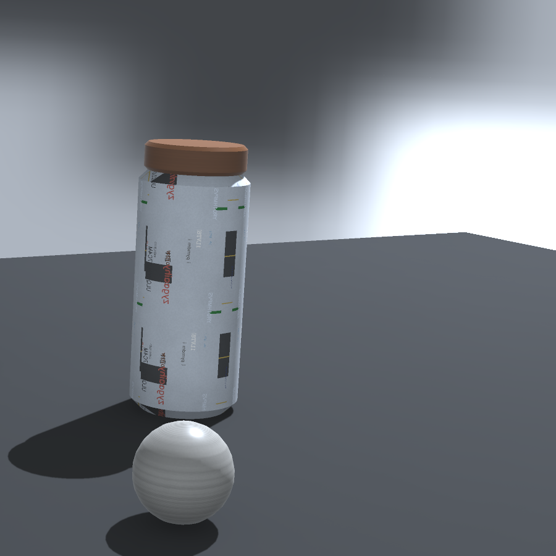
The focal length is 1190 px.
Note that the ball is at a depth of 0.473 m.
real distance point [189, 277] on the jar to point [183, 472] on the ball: 0.164 m
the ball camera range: 0.473 m
